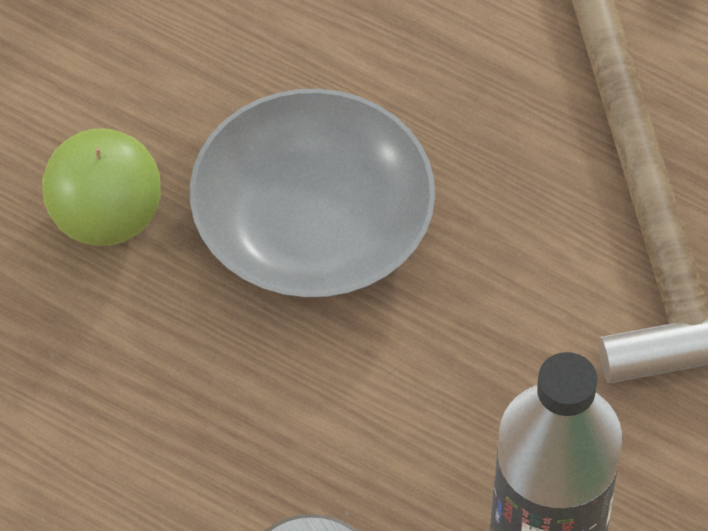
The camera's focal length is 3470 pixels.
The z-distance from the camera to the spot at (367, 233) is 2 m.
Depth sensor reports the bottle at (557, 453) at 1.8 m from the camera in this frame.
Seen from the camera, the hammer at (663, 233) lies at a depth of 2 m.
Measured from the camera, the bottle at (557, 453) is 1.8 m away.
